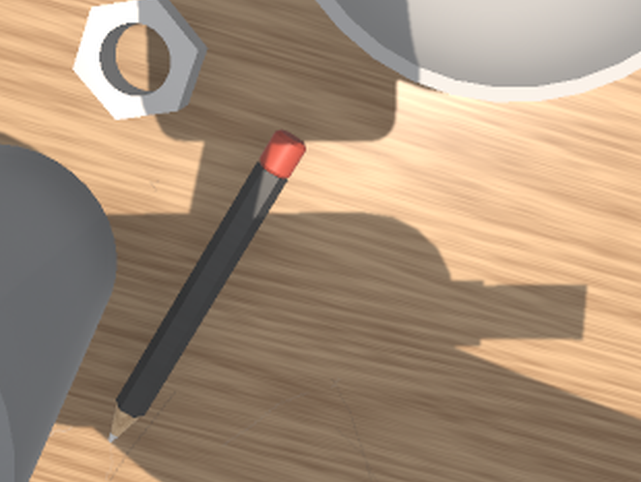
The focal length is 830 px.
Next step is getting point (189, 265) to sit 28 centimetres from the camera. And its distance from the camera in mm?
The distance between the lens and point (189, 265) is 219 millimeters.
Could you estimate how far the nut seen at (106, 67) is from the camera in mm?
The range from the camera to the nut seen at (106, 67) is 197 millimeters.
